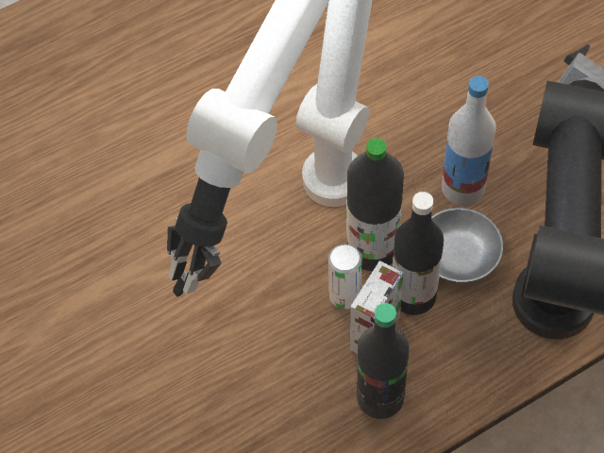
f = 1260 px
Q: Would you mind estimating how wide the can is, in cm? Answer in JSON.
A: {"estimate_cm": 5}
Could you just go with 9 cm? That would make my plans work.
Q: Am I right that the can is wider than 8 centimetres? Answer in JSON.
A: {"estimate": false}
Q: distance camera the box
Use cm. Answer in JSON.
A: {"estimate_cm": 193}
